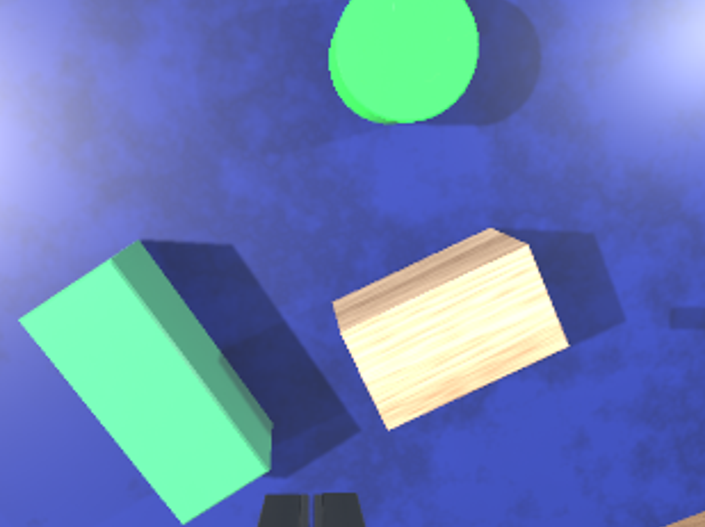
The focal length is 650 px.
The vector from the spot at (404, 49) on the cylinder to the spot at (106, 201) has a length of 5.7 inches.
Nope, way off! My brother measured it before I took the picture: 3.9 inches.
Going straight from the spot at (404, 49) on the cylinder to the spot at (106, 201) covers 3.9 inches.
